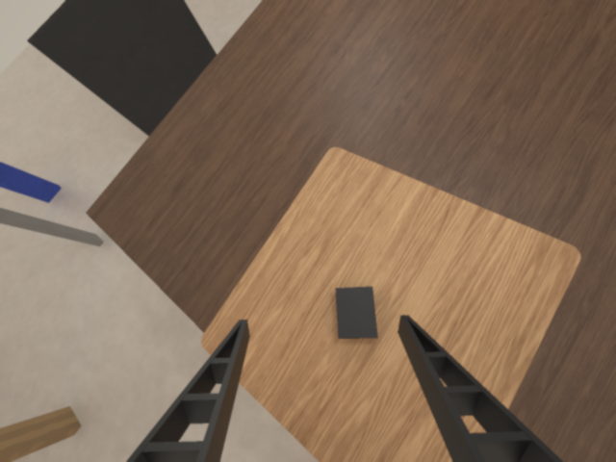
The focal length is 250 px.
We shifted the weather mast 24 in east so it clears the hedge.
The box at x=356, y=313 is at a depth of 15 in.
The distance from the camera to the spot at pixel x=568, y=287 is 13.7 in.
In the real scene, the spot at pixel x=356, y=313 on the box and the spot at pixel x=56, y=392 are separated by 77.3 in, point to point.
